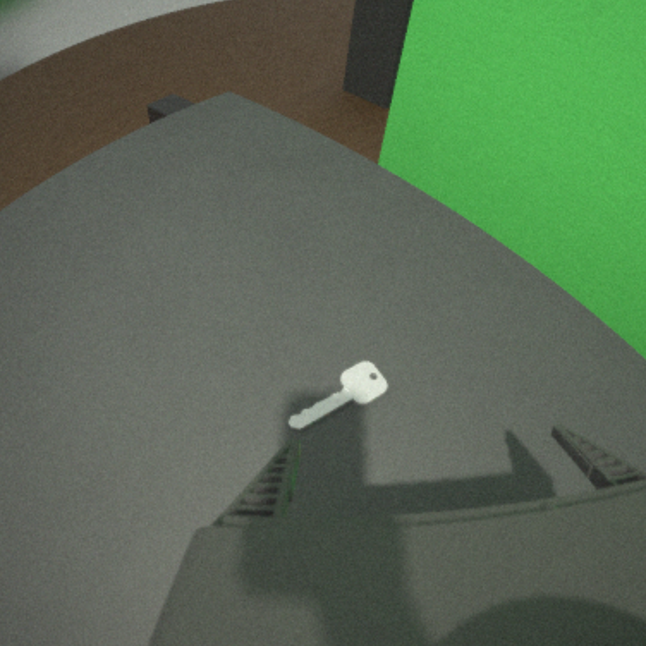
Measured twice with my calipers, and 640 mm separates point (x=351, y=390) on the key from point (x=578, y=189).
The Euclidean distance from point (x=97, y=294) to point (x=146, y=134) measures 235 mm.
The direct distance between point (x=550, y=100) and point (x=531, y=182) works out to 172 mm.
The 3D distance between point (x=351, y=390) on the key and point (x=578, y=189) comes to 640 mm.
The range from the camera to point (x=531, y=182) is 672 mm.
